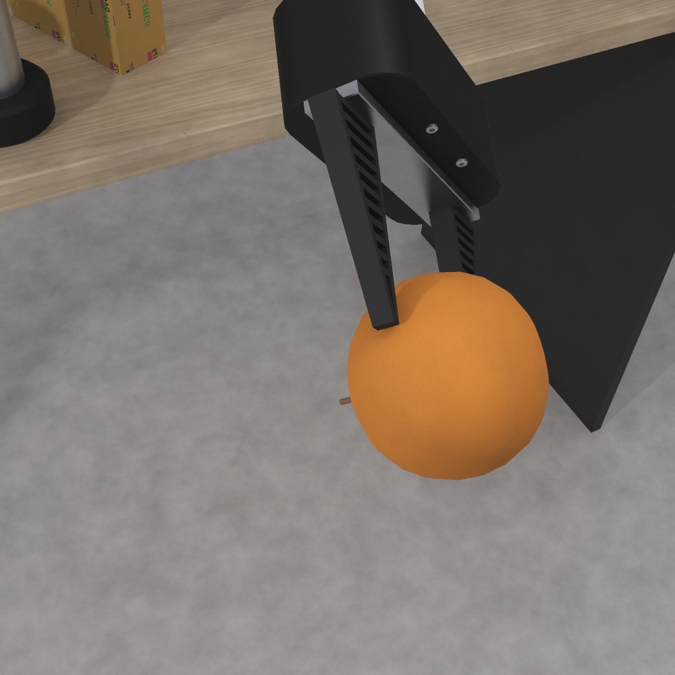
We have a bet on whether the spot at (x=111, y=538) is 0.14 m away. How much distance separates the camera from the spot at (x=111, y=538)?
1.439 m
